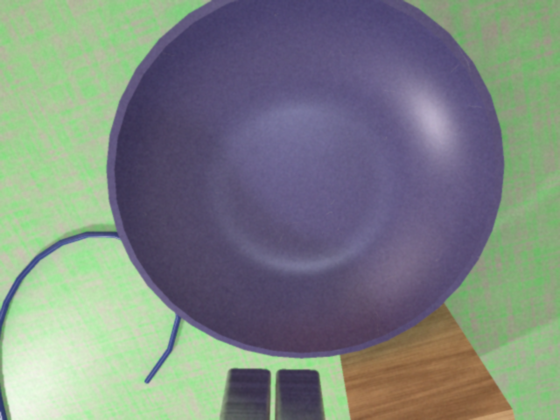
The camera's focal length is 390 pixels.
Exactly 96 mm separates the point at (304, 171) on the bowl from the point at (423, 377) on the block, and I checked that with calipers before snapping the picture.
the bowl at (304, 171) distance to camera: 169 mm
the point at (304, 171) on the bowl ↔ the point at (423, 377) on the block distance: 96 mm
